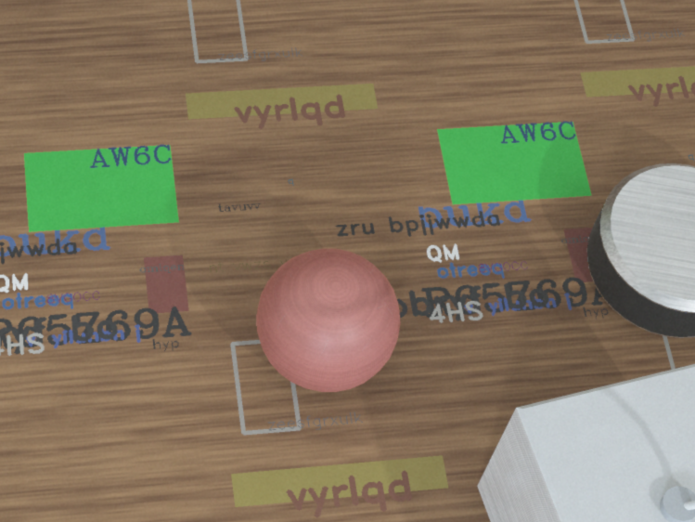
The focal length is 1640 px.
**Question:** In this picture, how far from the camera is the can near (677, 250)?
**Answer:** 31.6 inches

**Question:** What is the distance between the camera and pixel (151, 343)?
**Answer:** 30.8 inches

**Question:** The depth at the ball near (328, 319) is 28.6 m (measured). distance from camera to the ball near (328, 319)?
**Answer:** 28.6 m can't be right. It looks like about 28.6 inches.

